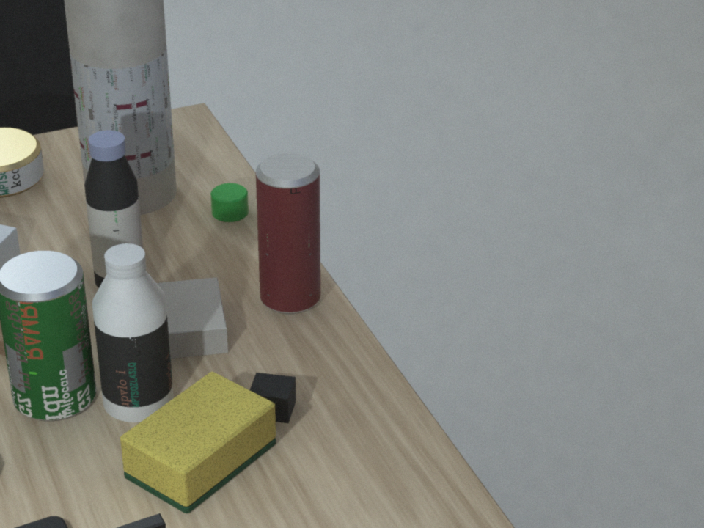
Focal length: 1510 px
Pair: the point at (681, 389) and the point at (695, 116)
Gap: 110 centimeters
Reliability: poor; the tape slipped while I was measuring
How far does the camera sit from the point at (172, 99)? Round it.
300 centimeters
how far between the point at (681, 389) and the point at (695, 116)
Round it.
86 centimeters
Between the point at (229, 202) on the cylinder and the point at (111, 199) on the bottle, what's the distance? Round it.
16 centimeters
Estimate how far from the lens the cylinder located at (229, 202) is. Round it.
141 centimeters
